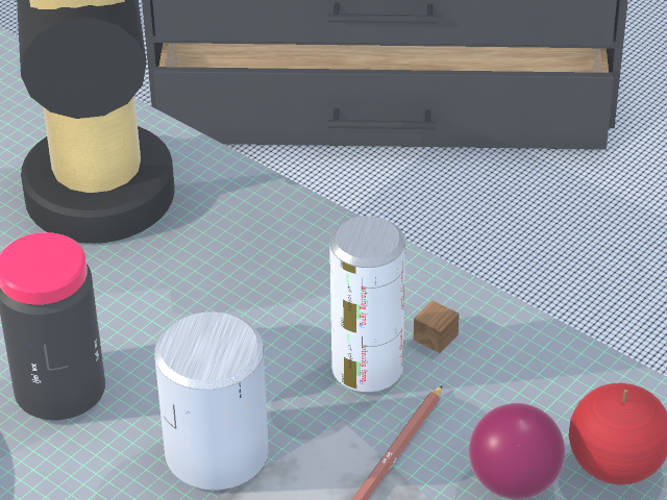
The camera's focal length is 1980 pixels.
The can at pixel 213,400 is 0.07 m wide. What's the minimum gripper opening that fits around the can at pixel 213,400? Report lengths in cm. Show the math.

Physical size ≈ 7.0 cm (your figure)
So the width is 7.0 cm.
